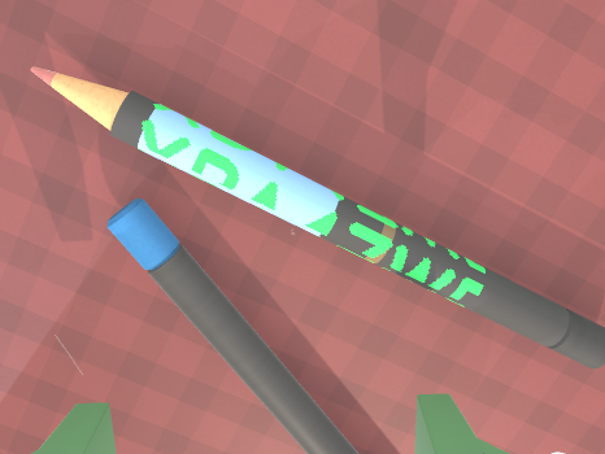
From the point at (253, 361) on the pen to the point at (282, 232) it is 1.2 inches.
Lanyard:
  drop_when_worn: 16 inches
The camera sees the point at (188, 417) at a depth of 5.9 inches.
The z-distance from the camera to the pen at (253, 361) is 5.3 inches.
